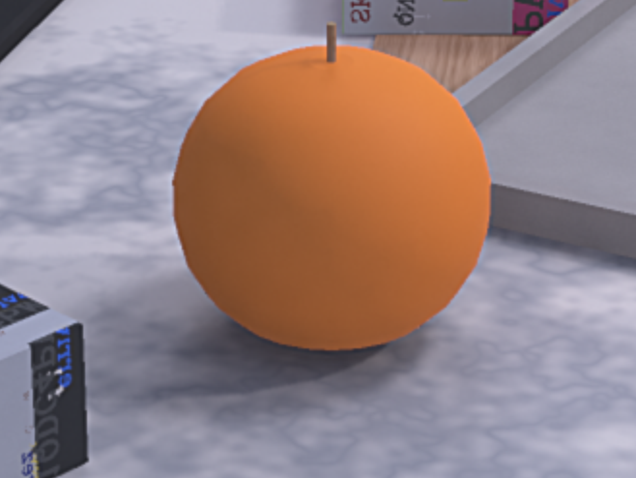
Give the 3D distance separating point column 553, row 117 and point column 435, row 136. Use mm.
That's roughly 169 mm.
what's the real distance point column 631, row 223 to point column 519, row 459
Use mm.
Around 117 mm.
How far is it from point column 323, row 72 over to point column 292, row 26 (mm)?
243 mm or so.
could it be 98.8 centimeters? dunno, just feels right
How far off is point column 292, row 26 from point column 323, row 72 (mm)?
Estimated: 243 mm.
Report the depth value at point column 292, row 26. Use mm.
That's 948 mm.
